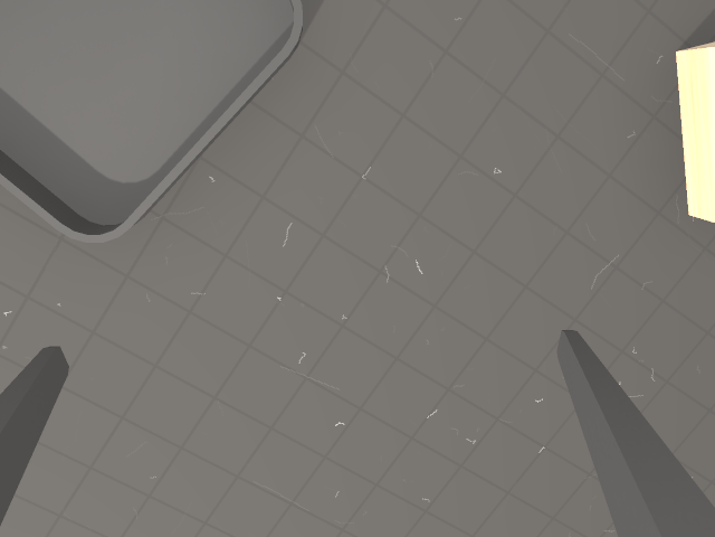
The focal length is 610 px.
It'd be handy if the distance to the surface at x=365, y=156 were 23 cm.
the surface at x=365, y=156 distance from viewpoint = 28 cm.
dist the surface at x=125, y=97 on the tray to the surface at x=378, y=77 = 11 cm.
